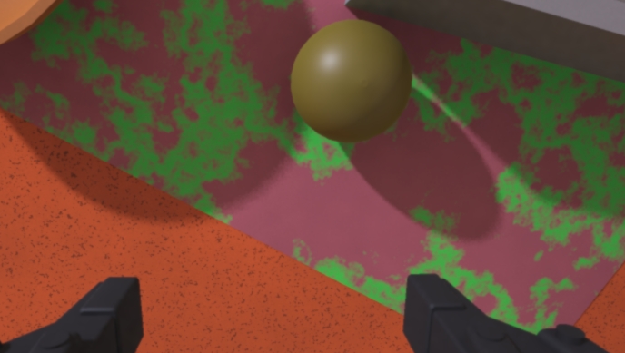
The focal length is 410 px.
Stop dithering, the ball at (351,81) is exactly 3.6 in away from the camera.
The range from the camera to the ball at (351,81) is 3.6 in.
